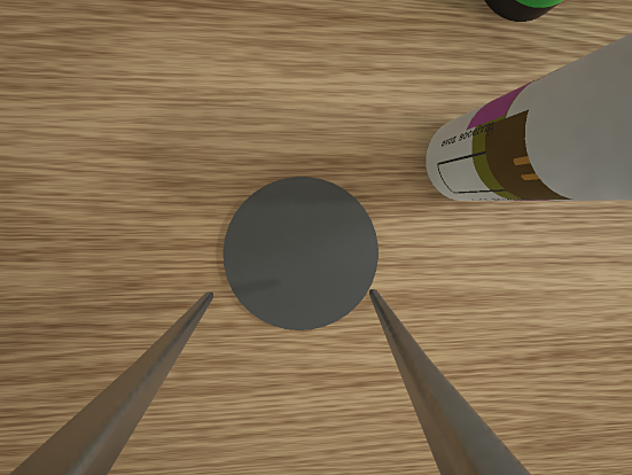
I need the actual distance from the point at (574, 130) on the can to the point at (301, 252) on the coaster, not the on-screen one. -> 142 millimeters.
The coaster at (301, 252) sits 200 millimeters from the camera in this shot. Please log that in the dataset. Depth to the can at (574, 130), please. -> 99 millimeters.
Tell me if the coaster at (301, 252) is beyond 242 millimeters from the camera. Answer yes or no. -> No.
